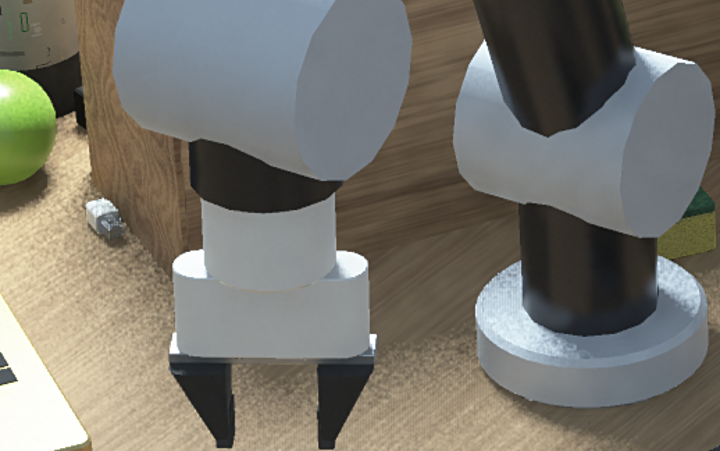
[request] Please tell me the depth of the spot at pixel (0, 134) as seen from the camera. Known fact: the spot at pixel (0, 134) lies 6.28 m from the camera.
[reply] 6.28 m
